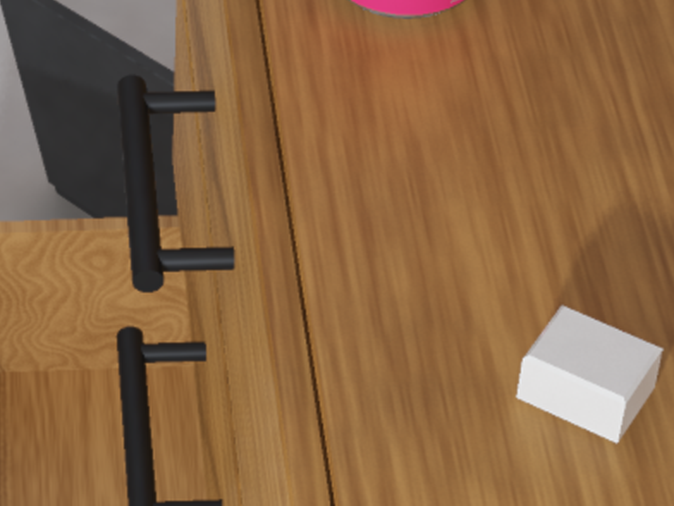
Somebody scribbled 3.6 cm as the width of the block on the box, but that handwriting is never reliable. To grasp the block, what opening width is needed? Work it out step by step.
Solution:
Distance from the camera ≈ 69.1 cm
Edges: (532, 347), (645, 398)
Size in the image = sqrt((645 - 532)^2 + (398 - 347)^2) = 124 px
Focal length ≈ 2480 px
Actual size = distance from the camera * size in the image / focal length = 69.1 * 124 / 2480 = 3.5 cm
